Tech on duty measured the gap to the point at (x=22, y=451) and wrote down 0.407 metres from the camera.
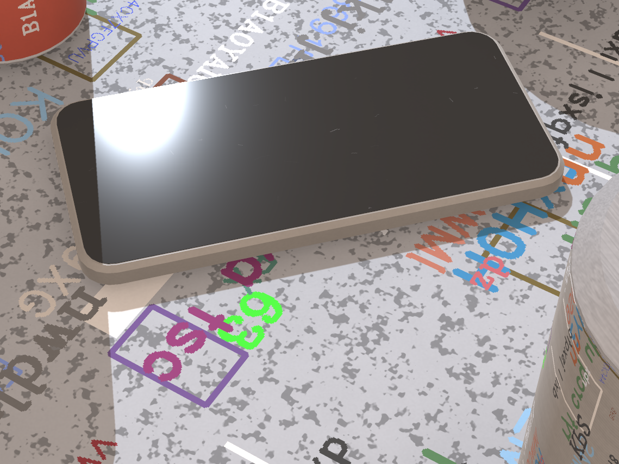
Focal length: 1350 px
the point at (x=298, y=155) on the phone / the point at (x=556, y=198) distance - 0.093 metres
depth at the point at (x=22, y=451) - 0.407 metres
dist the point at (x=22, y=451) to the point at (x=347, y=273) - 0.122 metres
